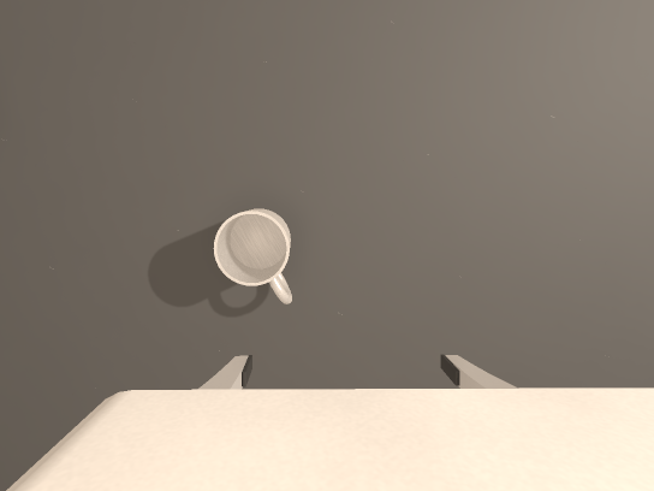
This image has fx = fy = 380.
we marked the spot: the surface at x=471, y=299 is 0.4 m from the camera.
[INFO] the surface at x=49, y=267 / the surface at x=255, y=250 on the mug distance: 0.2 m.
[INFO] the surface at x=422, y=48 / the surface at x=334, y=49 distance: 0.084 m.
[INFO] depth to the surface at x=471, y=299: 0.4 m.
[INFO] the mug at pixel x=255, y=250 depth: 0.373 m.
